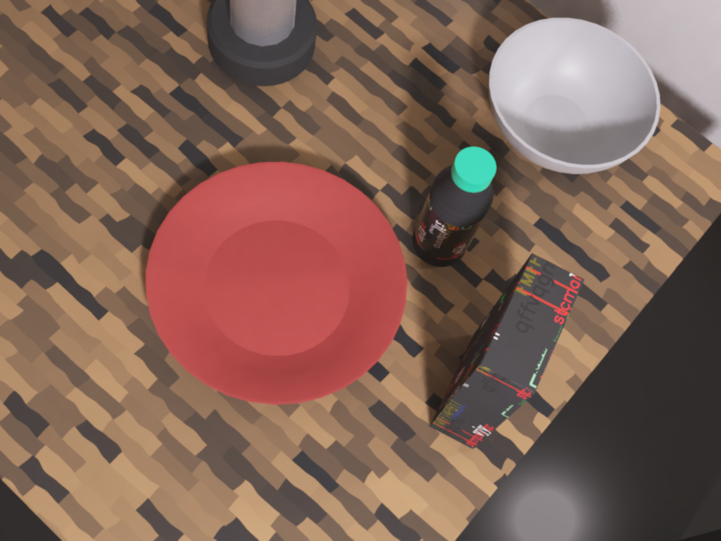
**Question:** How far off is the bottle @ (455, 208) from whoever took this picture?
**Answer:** about 694 millimeters

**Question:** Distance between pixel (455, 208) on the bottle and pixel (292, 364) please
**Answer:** about 174 millimeters

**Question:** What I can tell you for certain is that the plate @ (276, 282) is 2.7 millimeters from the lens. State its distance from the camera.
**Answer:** About 759 millimeters, going by the photo. Is 2.7 millimeters a typo?

